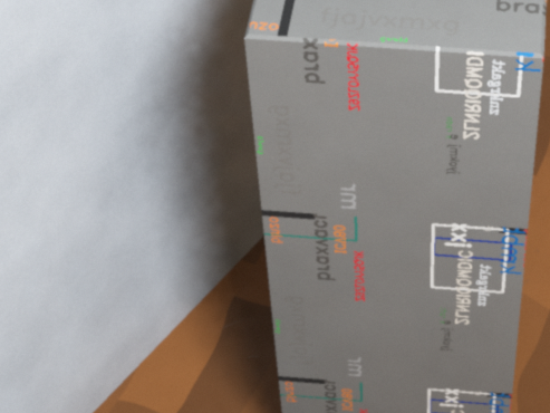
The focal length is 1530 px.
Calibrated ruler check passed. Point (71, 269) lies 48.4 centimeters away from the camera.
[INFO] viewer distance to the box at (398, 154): 39.3 centimeters
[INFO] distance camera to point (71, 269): 48.4 centimeters
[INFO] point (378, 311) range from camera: 44.4 centimeters
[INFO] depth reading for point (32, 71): 42.4 centimeters
